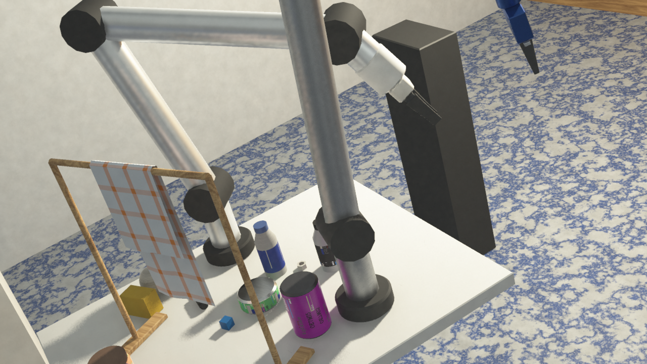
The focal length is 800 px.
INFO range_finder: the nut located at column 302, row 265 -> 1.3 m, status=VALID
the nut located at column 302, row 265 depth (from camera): 1.3 m
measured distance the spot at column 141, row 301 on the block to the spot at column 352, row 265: 0.4 m
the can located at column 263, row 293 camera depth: 1.2 m
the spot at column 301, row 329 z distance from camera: 1.1 m
